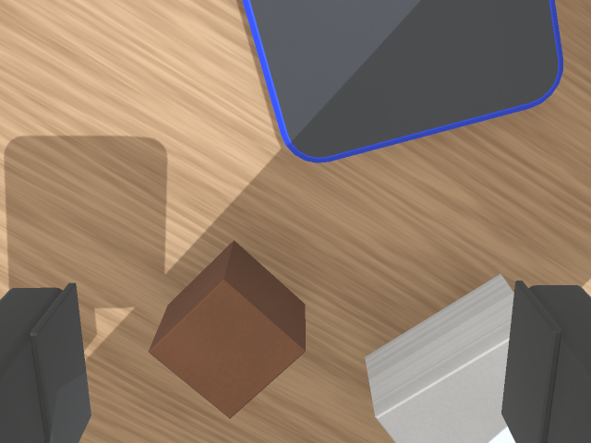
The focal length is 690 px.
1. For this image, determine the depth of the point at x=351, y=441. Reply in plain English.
Looks like 0.228 metres.
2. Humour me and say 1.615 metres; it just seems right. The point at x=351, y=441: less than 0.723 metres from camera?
Yes
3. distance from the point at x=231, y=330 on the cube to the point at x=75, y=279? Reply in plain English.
Estimated: 0.059 metres.
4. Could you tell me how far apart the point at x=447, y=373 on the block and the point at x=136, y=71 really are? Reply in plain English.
About 0.118 metres apart.
